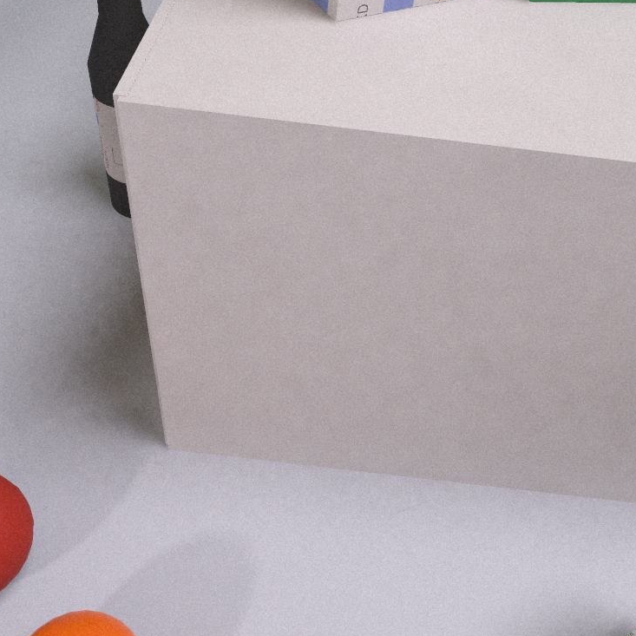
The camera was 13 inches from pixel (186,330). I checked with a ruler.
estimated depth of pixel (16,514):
13.4 inches
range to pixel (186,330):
13 inches
